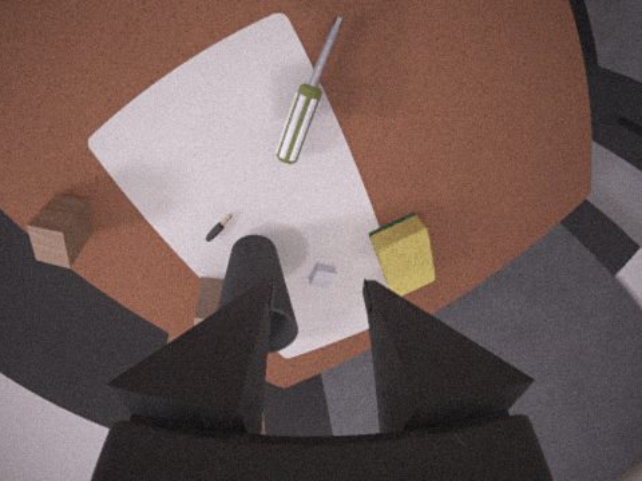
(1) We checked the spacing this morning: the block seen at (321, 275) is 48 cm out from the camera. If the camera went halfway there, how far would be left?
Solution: 24 cm
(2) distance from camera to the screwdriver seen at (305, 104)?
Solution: 30 cm
